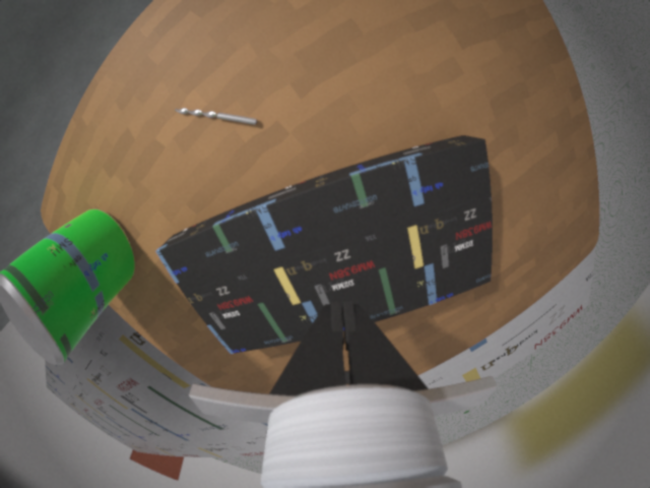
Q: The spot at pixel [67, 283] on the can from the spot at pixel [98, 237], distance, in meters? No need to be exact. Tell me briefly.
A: 0.05 m
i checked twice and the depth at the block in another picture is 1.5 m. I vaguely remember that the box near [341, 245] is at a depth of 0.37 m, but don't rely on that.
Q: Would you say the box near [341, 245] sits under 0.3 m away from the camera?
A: Yes
